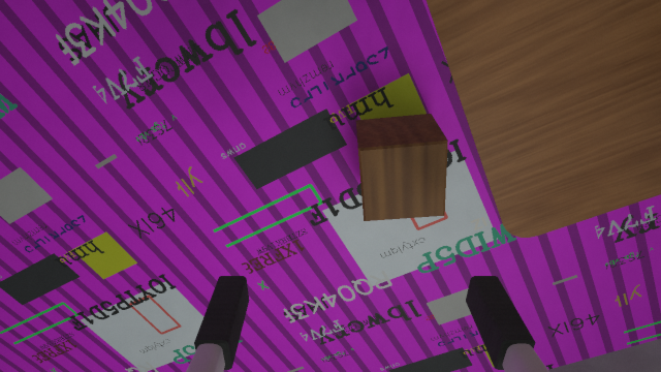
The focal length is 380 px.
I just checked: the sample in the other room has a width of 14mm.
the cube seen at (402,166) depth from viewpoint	149mm
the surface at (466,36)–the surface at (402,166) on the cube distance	61mm
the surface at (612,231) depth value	201mm
